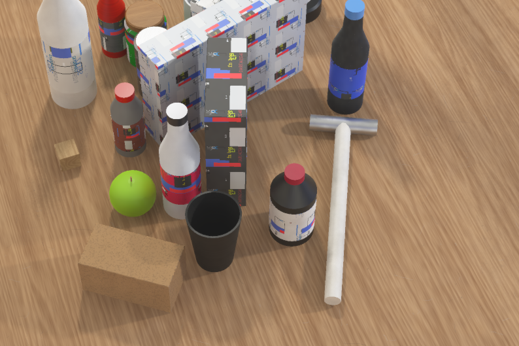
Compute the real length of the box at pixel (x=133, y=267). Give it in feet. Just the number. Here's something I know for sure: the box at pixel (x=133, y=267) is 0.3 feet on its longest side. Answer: 0.3
